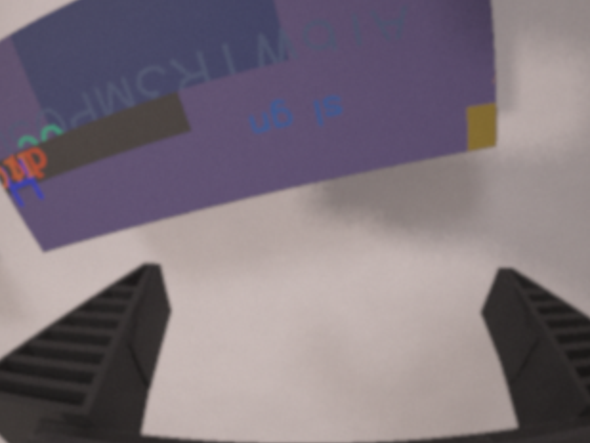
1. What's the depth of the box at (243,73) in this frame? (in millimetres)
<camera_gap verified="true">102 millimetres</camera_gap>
That's 102 millimetres.
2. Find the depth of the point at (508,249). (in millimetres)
The depth is 216 millimetres.
